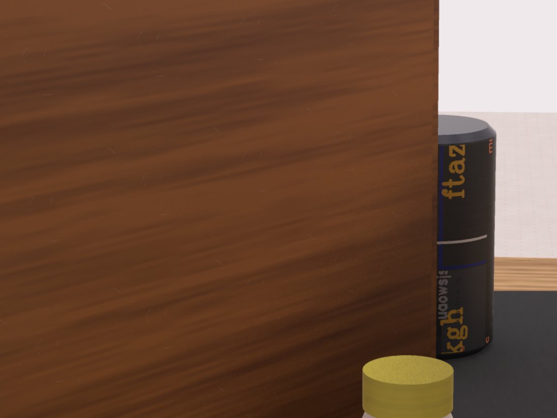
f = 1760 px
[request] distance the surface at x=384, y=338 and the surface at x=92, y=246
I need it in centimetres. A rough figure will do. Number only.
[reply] 19
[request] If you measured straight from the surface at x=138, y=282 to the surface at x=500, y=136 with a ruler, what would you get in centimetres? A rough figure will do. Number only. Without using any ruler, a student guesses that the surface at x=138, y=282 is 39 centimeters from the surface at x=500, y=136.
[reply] 440
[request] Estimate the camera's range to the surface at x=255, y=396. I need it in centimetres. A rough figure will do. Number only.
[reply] 76
